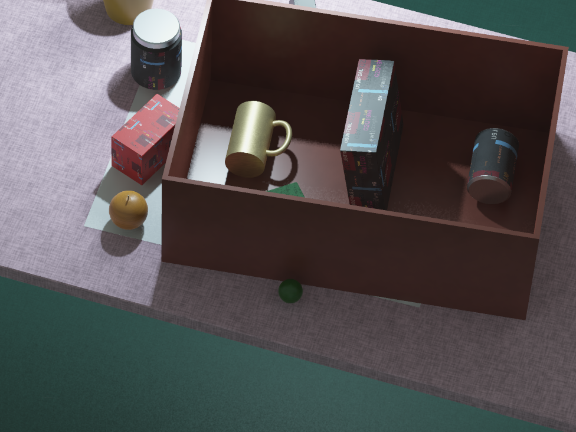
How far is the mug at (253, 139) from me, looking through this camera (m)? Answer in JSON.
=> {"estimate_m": 5.09}
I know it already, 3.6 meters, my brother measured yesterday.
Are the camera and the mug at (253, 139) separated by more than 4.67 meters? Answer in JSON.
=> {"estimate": false}
